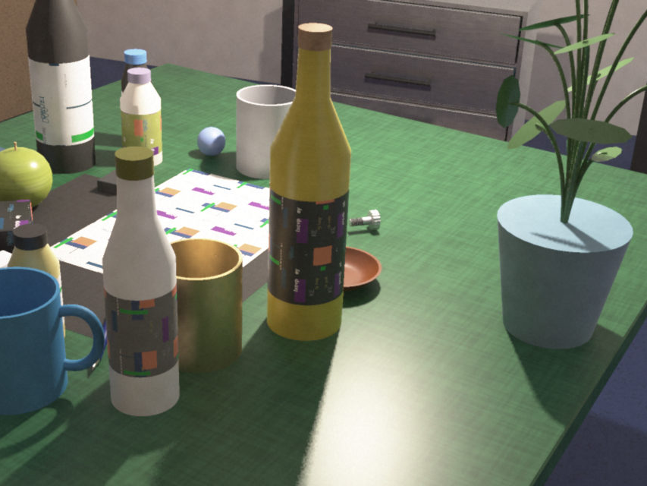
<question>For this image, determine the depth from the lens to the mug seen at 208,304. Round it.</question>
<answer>89 centimeters.</answer>
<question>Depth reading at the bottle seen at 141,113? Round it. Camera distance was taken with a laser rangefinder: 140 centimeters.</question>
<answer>140 centimeters.</answer>
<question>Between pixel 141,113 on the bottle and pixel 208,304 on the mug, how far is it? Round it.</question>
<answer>53 centimeters.</answer>
